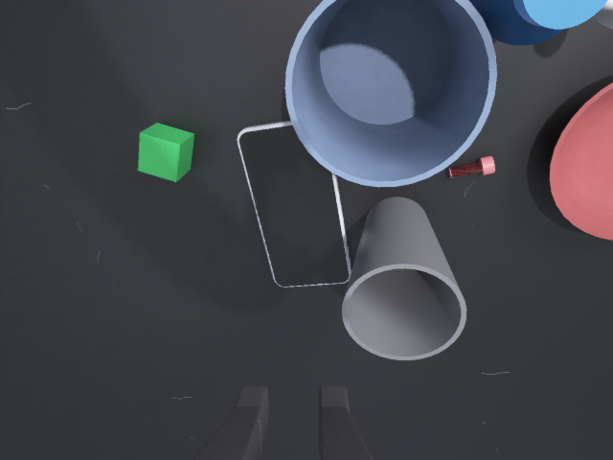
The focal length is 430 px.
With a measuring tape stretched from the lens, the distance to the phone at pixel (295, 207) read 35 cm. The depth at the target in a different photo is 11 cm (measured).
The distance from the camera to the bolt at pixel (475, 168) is 31 cm.
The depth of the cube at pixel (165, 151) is 32 cm.
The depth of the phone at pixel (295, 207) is 35 cm.
